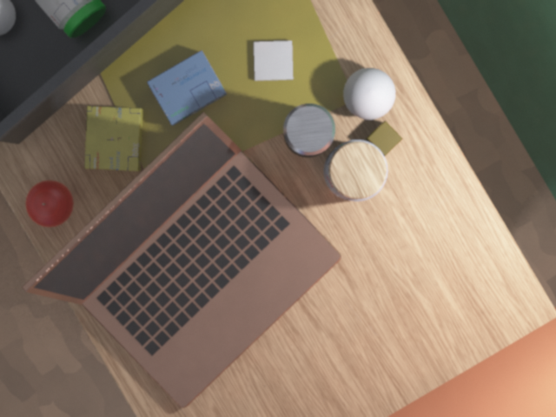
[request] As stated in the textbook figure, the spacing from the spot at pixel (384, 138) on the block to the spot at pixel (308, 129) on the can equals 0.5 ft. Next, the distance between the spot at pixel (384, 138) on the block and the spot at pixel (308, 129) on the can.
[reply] 0.5 ft.
